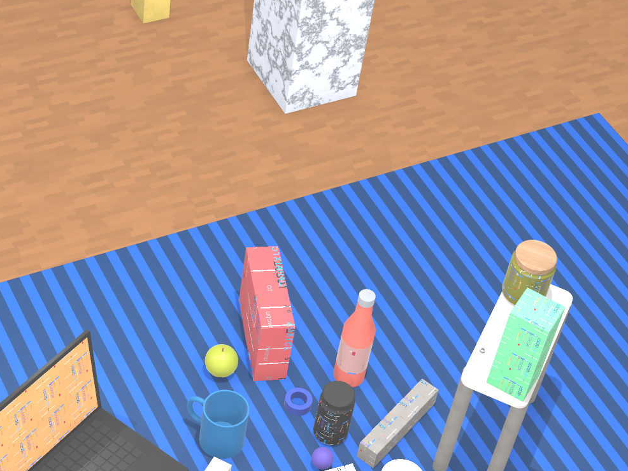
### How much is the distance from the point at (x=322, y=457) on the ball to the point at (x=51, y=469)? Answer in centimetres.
48 centimeters.

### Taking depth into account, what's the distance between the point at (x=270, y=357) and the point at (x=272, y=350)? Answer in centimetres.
2 centimeters.

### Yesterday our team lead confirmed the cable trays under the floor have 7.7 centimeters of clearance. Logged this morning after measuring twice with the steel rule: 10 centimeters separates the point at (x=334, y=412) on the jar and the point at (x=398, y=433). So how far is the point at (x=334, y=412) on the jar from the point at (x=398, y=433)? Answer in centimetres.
10 centimeters.

